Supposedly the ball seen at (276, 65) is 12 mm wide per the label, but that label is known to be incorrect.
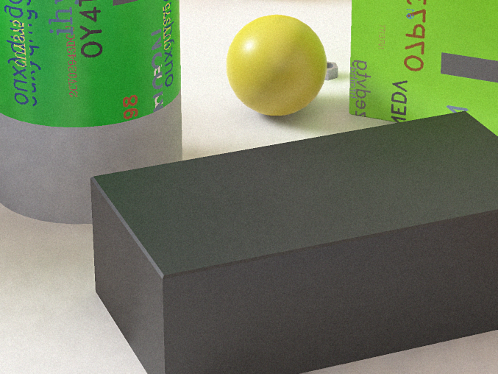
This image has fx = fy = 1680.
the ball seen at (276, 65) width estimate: 41 mm.
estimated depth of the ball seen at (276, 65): 693 mm.
